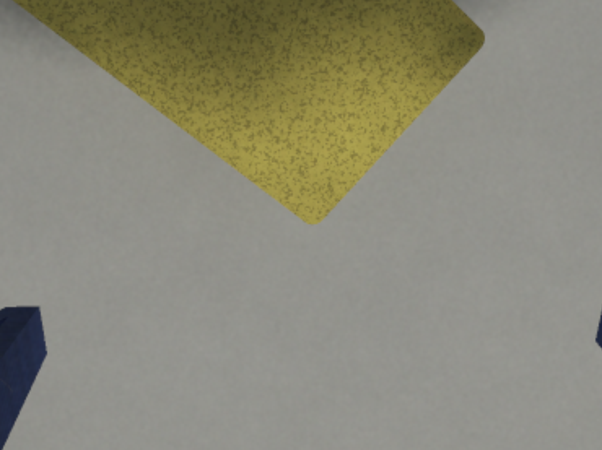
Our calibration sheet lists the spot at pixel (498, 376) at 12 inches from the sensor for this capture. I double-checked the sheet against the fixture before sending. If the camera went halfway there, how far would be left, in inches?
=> 6 inches
